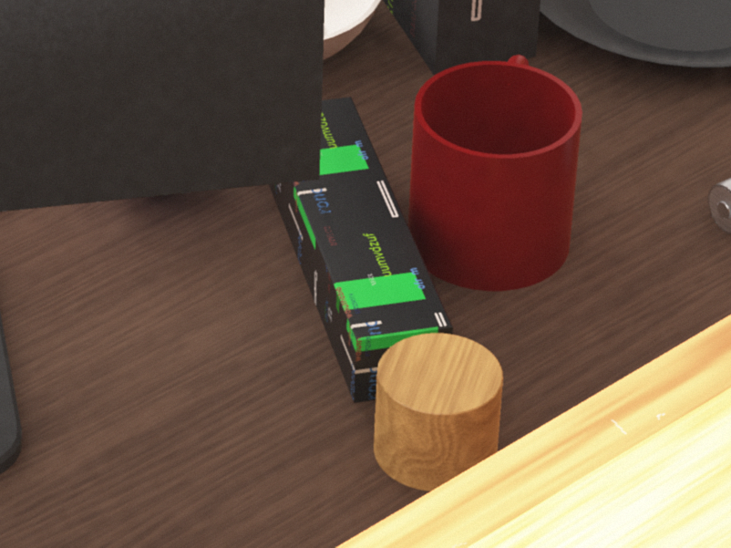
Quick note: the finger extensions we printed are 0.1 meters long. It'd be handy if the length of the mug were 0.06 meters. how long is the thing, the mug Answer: 0.11 meters.
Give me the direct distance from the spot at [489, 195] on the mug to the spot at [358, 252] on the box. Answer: 0.07 meters.
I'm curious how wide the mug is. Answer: 0.08 meters.
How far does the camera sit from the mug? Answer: 1.42 meters.
